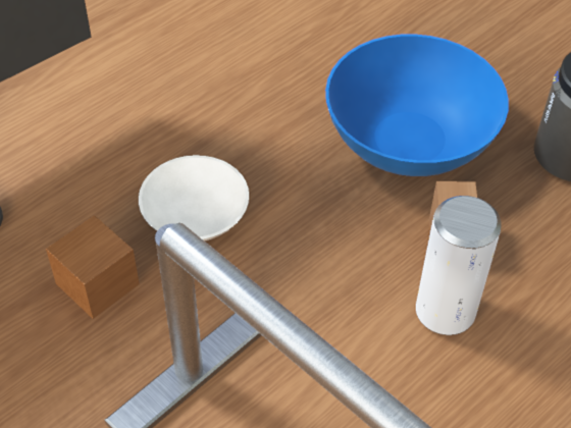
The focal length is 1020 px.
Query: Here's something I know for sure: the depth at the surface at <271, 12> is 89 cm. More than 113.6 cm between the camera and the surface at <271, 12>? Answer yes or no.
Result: no
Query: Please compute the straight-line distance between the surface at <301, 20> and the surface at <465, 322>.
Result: ~33.5 cm
